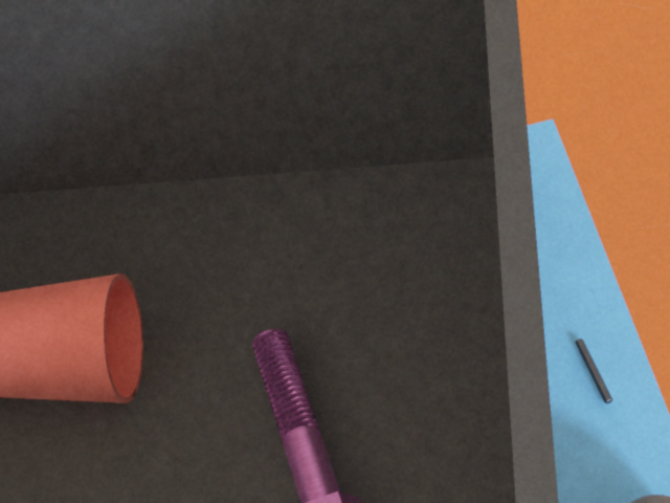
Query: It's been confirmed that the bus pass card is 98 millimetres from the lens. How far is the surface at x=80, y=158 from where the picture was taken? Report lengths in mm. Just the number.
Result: 717
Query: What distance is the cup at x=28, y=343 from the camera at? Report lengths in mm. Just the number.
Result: 614
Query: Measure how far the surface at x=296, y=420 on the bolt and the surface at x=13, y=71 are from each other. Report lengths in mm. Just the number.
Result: 239
